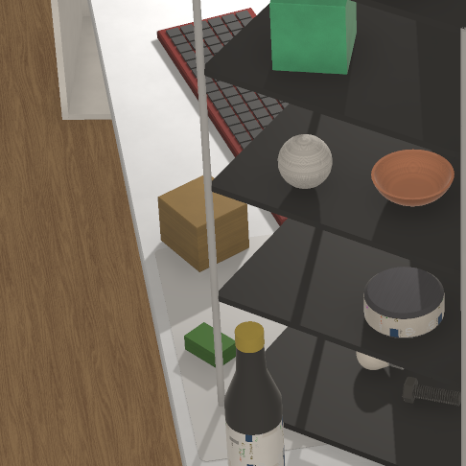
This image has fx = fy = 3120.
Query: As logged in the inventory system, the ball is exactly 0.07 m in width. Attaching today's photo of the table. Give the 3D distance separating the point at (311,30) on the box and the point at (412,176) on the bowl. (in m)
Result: About 0.28 m
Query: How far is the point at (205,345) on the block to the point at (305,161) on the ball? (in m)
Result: About 0.46 m
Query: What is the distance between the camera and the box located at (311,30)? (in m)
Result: About 3.95 m
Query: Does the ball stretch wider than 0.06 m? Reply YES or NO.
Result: YES
